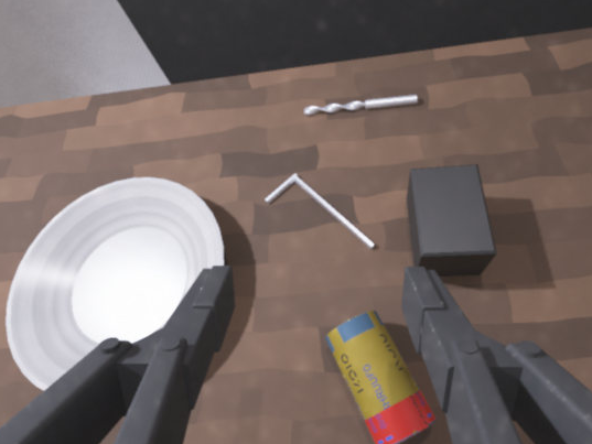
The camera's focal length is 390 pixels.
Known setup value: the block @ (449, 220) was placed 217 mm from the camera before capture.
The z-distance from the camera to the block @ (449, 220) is 217 mm.
